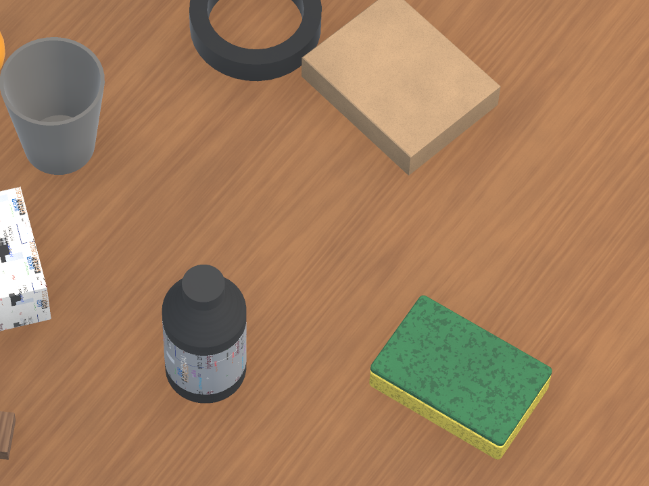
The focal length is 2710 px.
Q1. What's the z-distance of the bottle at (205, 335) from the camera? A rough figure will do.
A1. 1.9 meters

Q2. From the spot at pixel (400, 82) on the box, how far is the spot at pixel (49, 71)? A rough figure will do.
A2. 0.3 meters

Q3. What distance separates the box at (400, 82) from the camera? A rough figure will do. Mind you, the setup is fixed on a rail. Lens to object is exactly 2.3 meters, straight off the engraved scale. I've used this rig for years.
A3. 2.3 meters

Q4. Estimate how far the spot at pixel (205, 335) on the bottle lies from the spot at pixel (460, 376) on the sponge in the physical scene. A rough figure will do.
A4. 0.2 meters

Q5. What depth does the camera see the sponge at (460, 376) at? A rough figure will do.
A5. 2.2 meters

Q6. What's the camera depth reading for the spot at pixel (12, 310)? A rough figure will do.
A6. 2.2 meters

